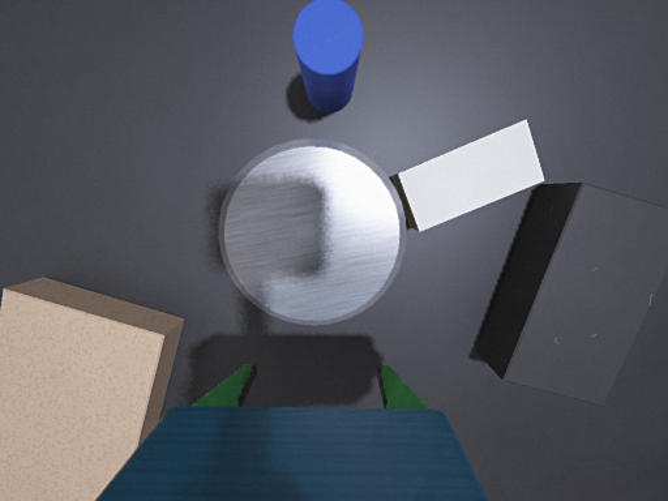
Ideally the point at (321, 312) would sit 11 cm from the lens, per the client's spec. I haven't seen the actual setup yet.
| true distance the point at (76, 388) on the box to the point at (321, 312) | 14 cm |
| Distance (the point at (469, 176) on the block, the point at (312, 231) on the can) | 8 cm |
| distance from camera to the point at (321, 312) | 15 cm |
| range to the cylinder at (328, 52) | 11 cm |
